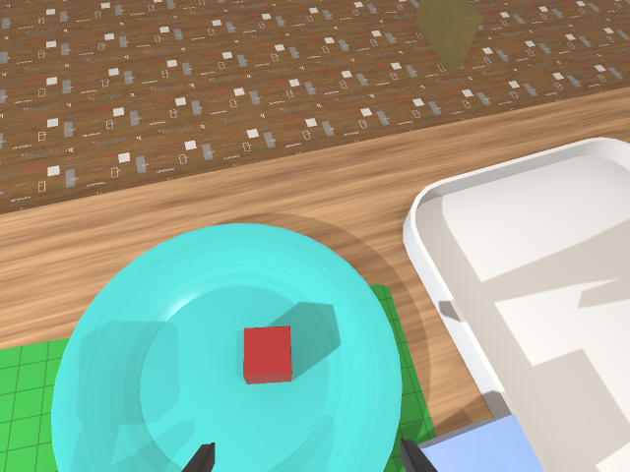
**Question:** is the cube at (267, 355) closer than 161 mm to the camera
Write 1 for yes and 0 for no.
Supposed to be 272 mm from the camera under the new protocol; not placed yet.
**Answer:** 0

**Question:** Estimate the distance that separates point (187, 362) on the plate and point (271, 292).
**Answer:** about 70 mm

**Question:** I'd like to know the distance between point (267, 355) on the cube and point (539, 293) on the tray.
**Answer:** about 206 mm

